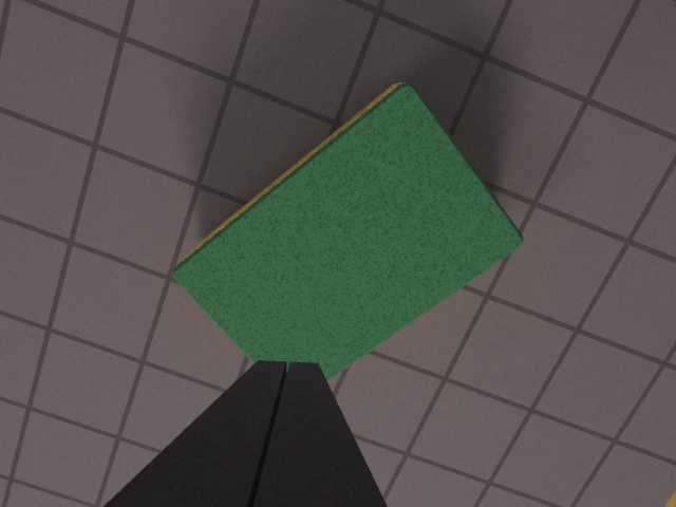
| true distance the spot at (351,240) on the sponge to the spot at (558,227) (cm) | 9.2 |
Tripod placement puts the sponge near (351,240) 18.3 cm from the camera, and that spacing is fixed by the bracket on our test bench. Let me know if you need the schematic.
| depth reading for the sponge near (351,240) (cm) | 18.3 |
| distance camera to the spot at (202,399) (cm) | 24.5 |
